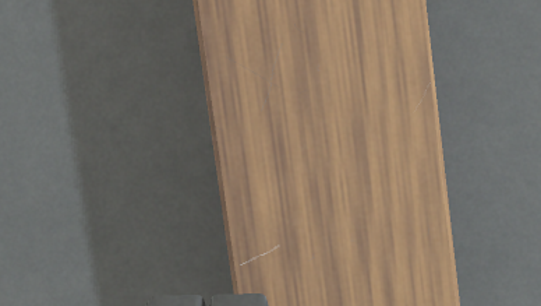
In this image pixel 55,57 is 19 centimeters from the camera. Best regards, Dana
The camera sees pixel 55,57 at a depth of 19 centimeters.
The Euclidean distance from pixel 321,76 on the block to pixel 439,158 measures 3 centimeters.
